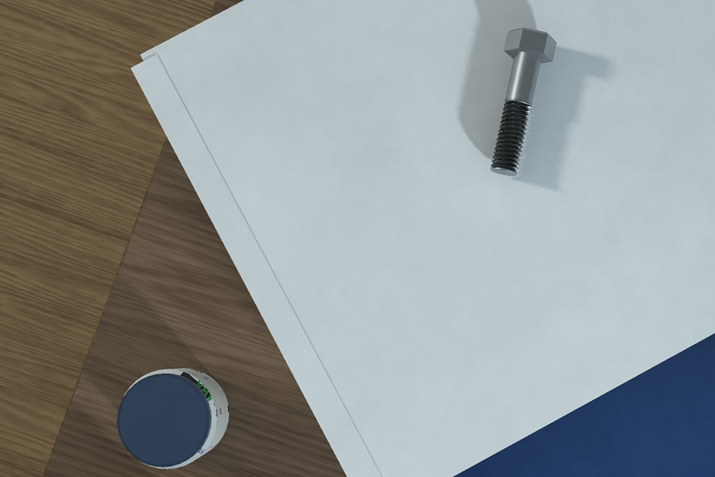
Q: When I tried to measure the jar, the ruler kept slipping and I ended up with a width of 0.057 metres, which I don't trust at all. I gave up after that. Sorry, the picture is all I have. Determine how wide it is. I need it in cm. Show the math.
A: Depth ~ 85.7 cm
Endpoints: (173, 369), (173, 468)
Span in pixels = 468 - 369 = 99 px
Focal length ~ 1220 px
Actual span = depth * span in pixels / focal length = 85.7 * 99 / 1220 = 7.0 cm
